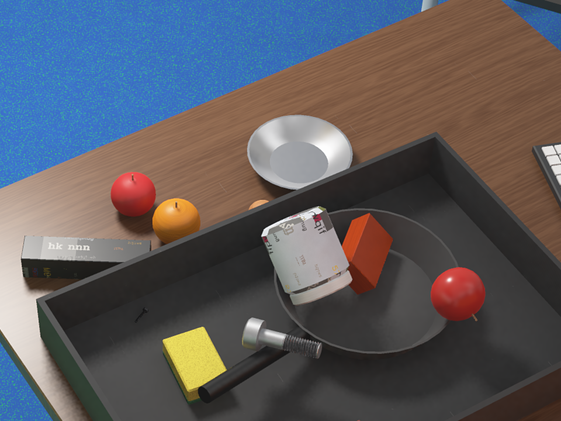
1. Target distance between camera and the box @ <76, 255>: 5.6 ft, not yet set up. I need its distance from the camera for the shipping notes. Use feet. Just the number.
6.2
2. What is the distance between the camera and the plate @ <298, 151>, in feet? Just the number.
6.8
